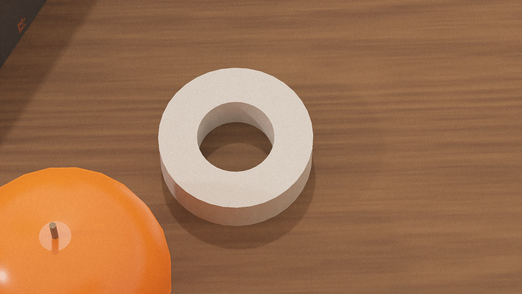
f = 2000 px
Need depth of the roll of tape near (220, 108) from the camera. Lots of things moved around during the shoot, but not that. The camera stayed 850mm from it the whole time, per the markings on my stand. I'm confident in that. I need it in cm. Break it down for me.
Depth = 85.0 cm (from the question)
No estimate is needed, so the answer is 85.0 cm.
